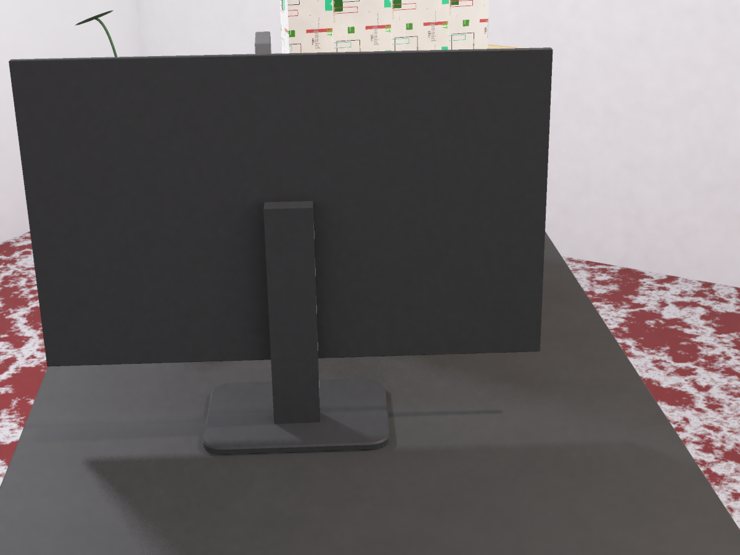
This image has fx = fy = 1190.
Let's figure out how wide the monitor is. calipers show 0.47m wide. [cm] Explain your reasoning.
Physical size ≈ 47.0 cm (from the question)
Answer: 47.0 cm
